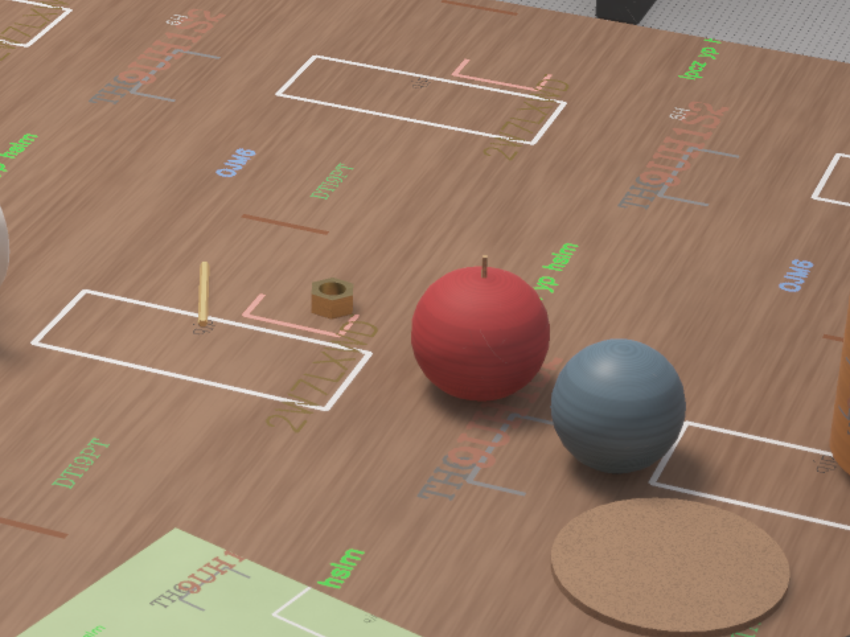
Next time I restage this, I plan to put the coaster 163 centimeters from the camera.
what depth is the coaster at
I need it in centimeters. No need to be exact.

~118 centimeters.

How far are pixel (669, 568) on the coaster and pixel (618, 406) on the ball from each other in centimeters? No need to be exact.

~7 centimeters.

